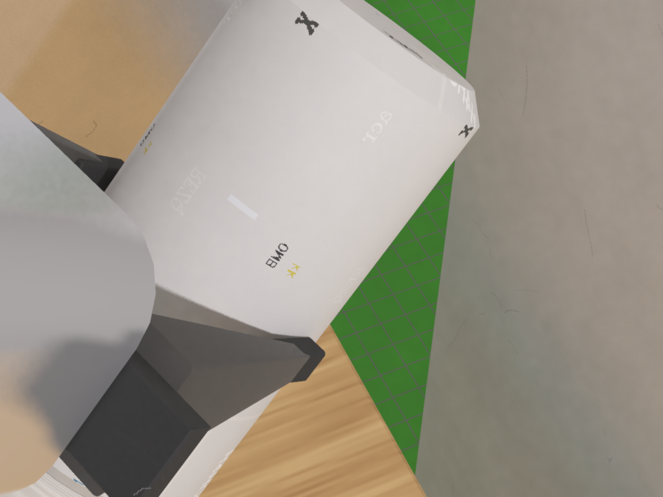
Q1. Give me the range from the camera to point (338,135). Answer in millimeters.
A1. 268 millimeters

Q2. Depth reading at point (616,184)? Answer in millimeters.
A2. 525 millimeters

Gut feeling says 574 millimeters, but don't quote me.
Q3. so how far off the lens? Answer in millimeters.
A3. 525 millimeters

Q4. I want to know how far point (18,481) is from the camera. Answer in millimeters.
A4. 209 millimeters

